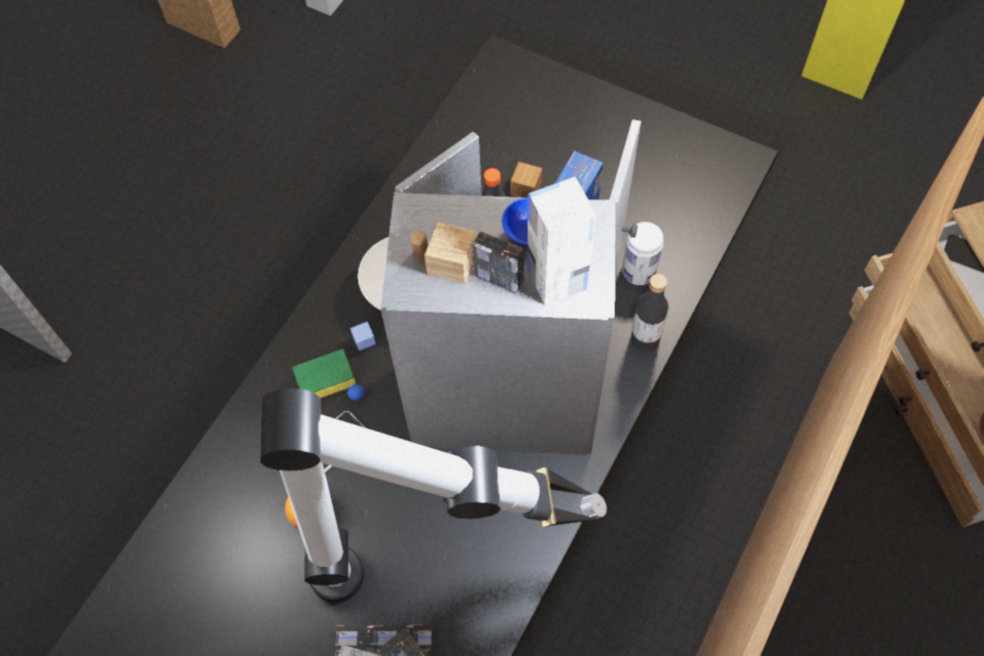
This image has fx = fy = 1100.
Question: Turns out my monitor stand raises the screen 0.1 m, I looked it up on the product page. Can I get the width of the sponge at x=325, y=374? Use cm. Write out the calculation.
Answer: Distance ≈ 216.9 cm
Endpoints: (298, 385), (348, 367)
Apparent span = sqrt((348 - 298)^2 + (385 - 367)^2) = 53 px
True span = distance * apparent span / focal length = 216.9 * 53 / 1100 = 10.5 cm
